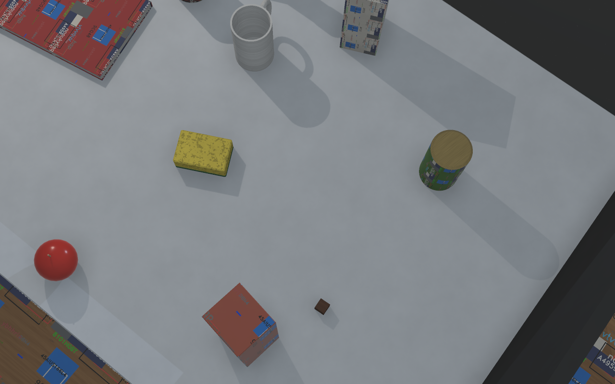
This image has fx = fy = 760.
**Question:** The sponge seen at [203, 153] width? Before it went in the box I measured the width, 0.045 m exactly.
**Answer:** 0.045 m

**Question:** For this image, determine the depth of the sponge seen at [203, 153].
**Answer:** 0.91 m

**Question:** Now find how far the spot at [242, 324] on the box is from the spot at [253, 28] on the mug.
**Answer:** 0.405 m

